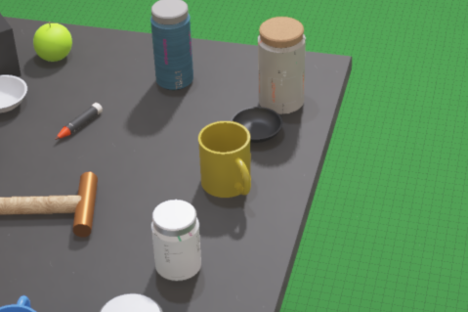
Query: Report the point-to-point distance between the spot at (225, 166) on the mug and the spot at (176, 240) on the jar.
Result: roughly 0.18 metres
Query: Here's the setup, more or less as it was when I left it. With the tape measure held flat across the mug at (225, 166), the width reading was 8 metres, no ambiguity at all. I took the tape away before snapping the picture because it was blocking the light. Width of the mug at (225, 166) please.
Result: It looks closer to 0.07 metres, so I'd double-check that 8 metres.
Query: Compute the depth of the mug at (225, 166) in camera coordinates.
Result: roughly 1.55 metres
